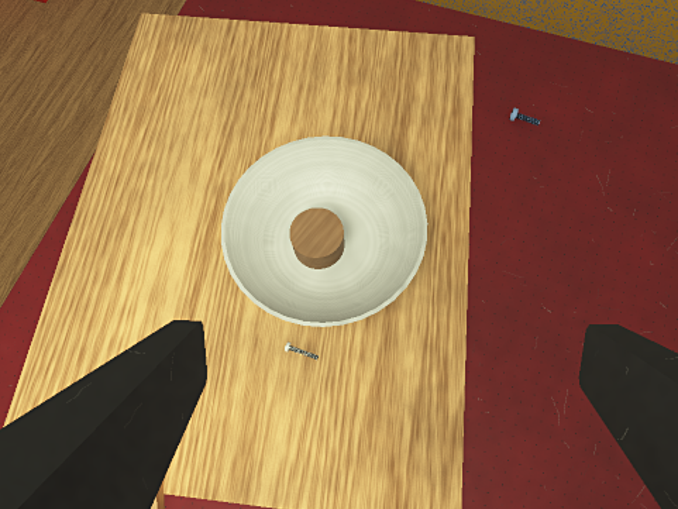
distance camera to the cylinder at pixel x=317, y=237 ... 38.6cm
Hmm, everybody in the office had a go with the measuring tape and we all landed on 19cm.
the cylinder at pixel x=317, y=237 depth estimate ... 19cm
